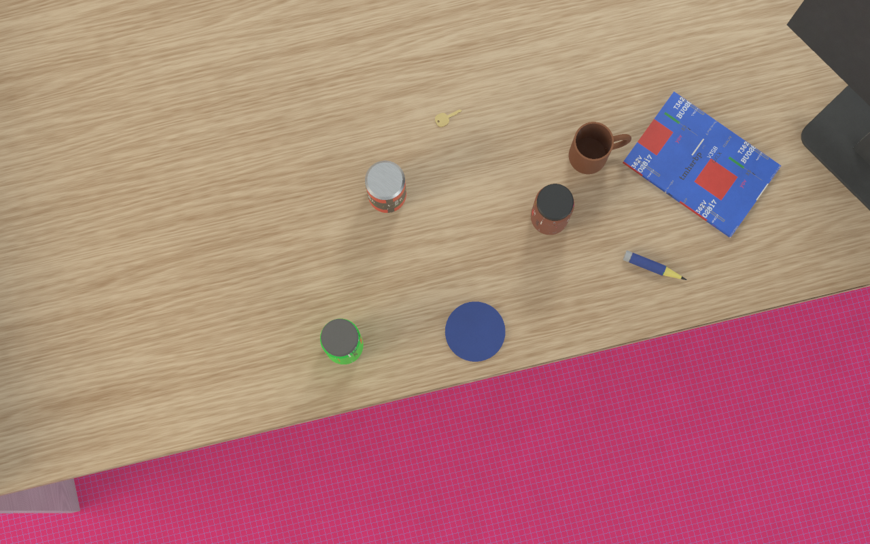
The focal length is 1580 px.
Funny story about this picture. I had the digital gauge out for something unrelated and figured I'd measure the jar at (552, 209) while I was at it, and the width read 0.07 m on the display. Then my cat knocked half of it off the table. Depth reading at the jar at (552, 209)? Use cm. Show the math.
True size = 7.0 cm (as stated)
Opposite edges: (534, 201), (569, 217)
Size in pixels = √((569 − 534)² + (217 − 201)²) = 38 px
Depth = focal length × true size ÷ size in pixels = 1580 × 7.0 ÷ 38 = 291.1 cm
